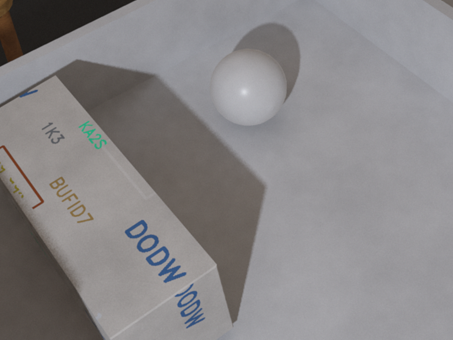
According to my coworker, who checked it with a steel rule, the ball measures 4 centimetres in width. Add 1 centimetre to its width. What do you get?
5 centimetres
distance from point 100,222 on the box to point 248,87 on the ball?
12 centimetres
